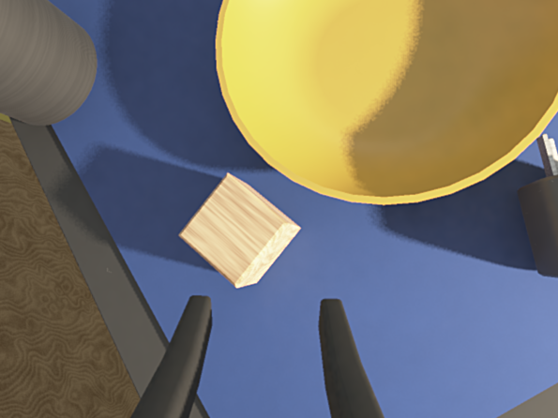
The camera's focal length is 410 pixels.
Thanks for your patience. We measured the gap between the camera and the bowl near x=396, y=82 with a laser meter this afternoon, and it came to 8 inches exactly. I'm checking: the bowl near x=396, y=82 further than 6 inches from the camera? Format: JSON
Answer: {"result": true}
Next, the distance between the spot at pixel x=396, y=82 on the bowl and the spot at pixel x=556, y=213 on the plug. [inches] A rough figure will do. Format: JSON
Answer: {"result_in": 4}
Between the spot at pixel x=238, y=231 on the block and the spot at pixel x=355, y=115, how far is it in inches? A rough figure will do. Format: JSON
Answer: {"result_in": 3}
